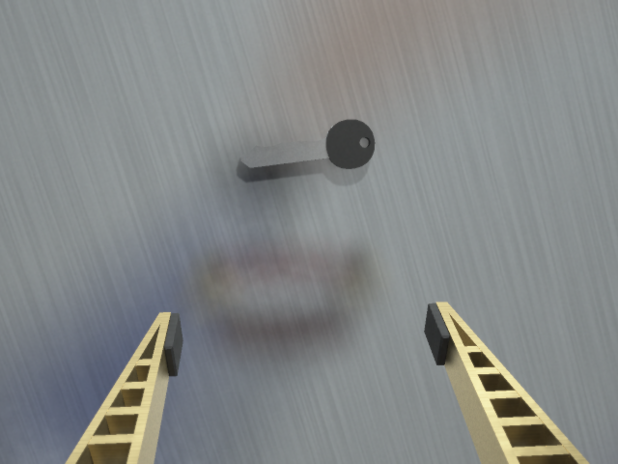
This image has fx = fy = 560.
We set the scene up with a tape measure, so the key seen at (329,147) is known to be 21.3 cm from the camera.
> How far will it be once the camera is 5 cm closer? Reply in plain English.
That comes to 16.3 cm.
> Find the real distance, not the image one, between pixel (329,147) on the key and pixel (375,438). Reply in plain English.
Straight line: 11.9 cm.
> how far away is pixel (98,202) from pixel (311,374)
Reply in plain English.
It comes to 10.7 cm.
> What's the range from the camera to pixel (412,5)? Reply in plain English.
It's 21.4 cm away.
